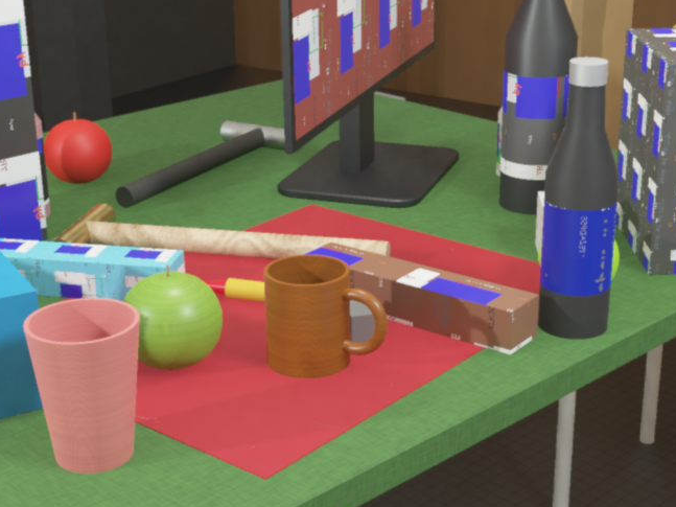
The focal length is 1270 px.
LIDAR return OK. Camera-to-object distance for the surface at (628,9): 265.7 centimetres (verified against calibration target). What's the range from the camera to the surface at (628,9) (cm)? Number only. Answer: 265.7
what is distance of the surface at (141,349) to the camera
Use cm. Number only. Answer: 98.1
